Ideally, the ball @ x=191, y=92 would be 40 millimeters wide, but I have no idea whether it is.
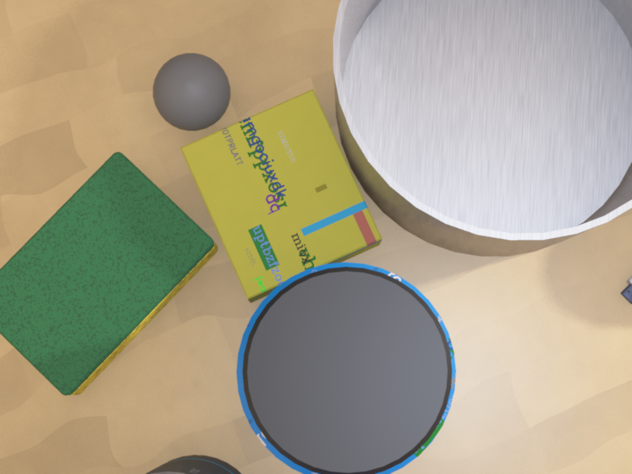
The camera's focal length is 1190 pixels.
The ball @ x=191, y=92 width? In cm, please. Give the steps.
Depth ≈ 60.2 cm
Edges: (157, 109), (225, 74)
Span in the image = sqrt((225 - 157)^2 + (109 - 74)^2) = 76 px
True span = depth * span in the image / focal length = 60.2 * 76 / 1190 = 3.8 cm
